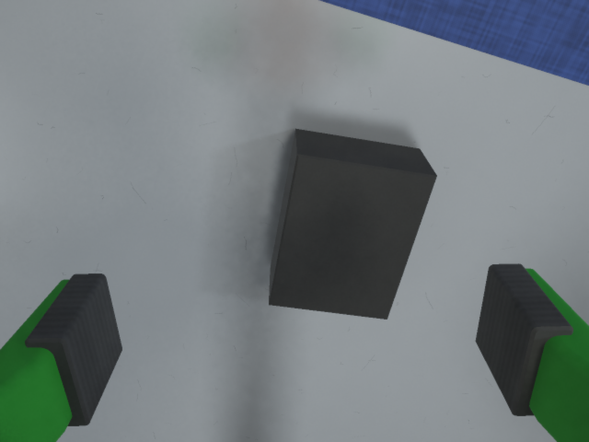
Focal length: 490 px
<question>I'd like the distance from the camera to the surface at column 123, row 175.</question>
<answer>22 centimetres.</answer>
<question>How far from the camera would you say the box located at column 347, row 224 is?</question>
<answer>20 centimetres.</answer>
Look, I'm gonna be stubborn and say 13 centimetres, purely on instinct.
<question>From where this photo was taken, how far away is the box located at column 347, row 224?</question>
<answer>20 centimetres.</answer>
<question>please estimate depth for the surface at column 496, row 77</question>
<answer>21 centimetres.</answer>
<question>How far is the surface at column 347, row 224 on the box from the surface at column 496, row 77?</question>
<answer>9 centimetres.</answer>
